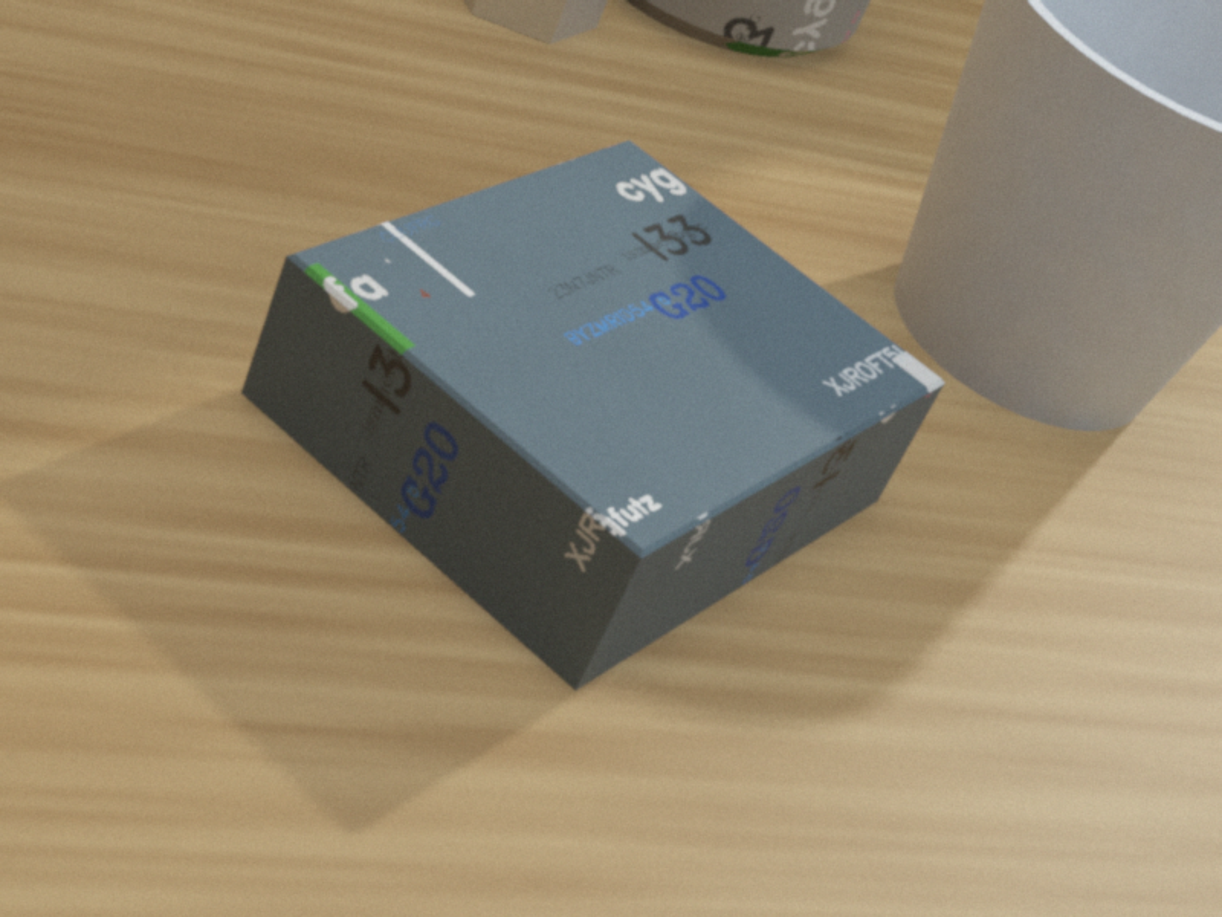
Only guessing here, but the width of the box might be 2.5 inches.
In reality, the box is 3.4 inches wide.
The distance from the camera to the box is 13.6 inches.
